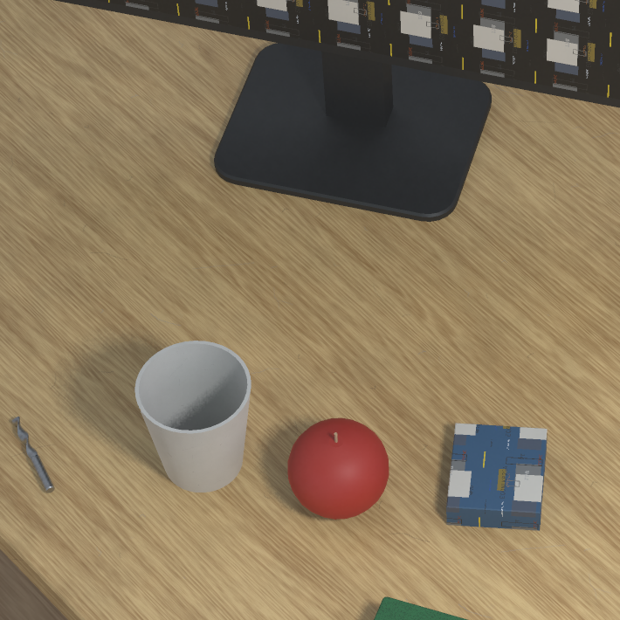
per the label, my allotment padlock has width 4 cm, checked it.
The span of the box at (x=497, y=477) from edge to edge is 7 cm.
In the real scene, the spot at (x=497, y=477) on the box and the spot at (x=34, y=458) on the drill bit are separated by 38 cm, point to point.
